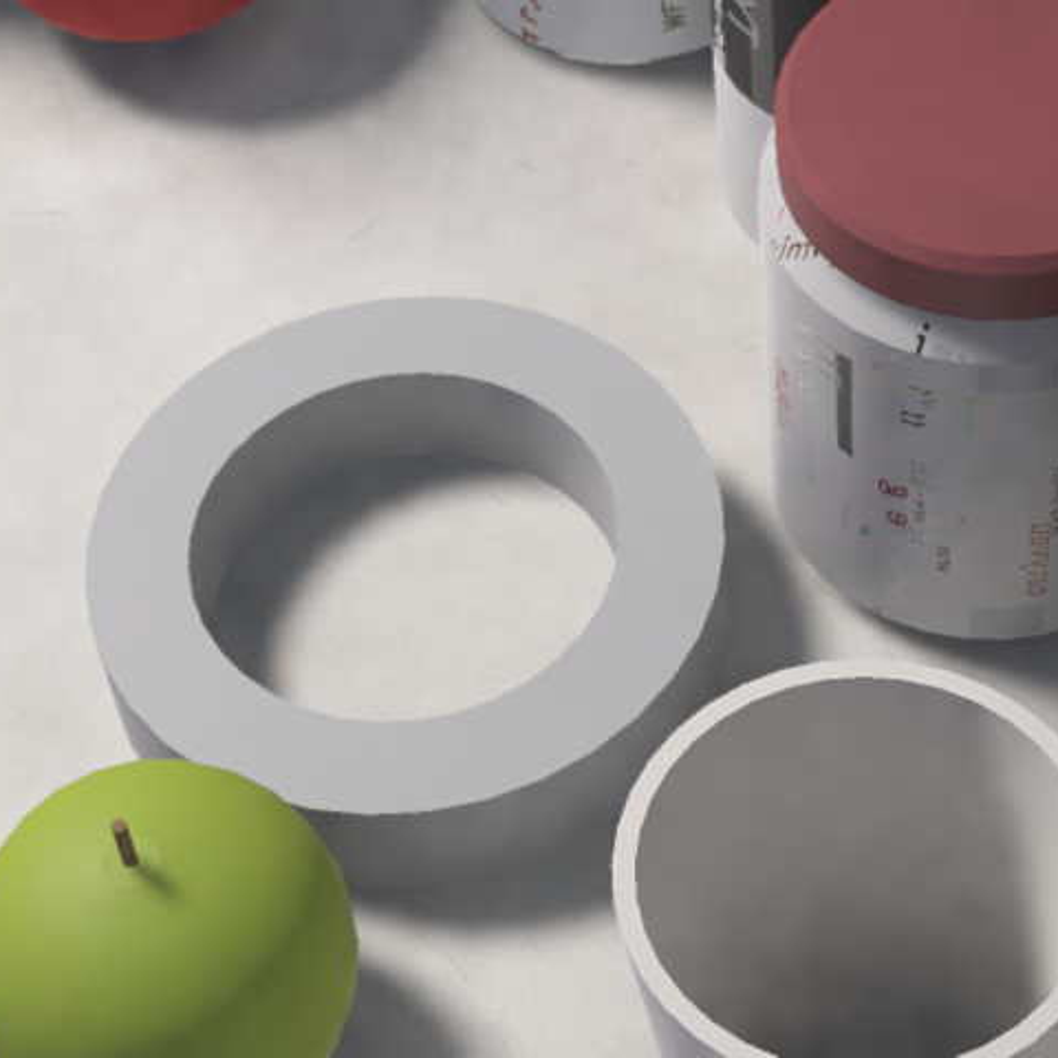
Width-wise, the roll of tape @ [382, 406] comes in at 11.1 centimetres.
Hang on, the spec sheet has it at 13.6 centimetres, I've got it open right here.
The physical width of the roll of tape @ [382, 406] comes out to 13.6 centimetres.
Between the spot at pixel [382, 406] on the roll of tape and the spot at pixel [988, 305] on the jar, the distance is 17 centimetres.
